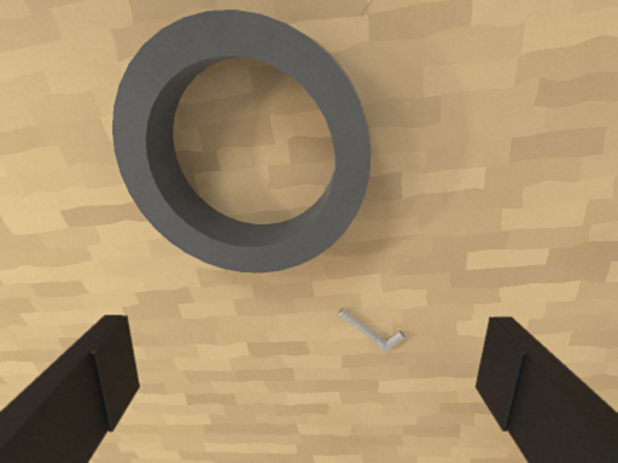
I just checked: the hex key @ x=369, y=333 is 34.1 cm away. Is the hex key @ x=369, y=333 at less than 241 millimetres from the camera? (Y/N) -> N
